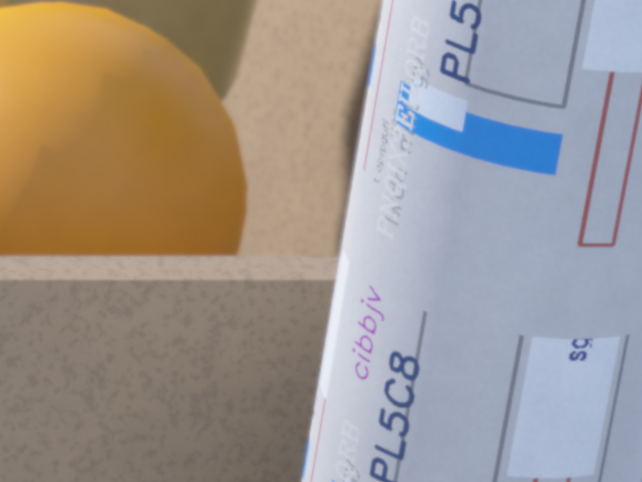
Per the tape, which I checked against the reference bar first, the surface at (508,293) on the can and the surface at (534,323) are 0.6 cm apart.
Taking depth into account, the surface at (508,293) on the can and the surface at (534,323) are 0.6 cm apart.
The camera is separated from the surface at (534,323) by 72.3 cm.
